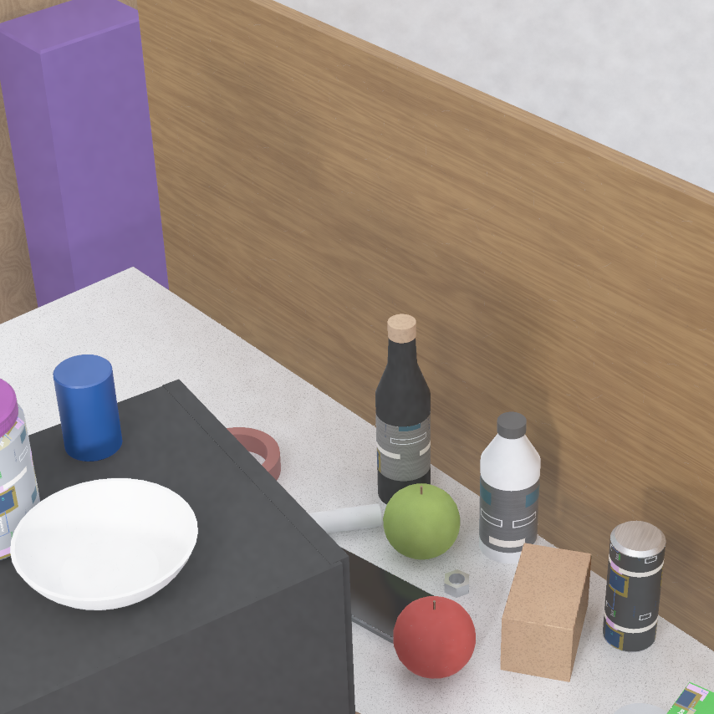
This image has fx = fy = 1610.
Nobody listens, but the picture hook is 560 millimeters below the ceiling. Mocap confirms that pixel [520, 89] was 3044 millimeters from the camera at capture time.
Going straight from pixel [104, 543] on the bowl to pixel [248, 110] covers 776 millimeters.
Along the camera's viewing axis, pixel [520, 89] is 3044 millimeters out.
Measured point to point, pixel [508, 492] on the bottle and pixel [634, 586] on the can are 149 millimeters apart.
